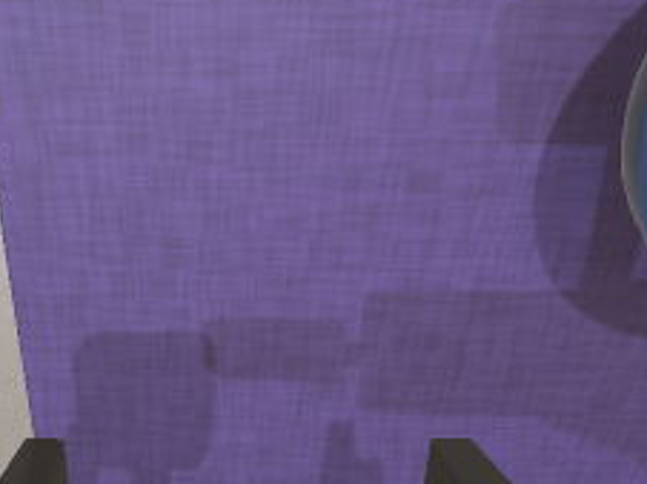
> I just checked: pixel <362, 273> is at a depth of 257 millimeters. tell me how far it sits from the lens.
Depth: 257 millimeters.
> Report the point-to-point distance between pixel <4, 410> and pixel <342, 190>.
I get 1539 millimeters.
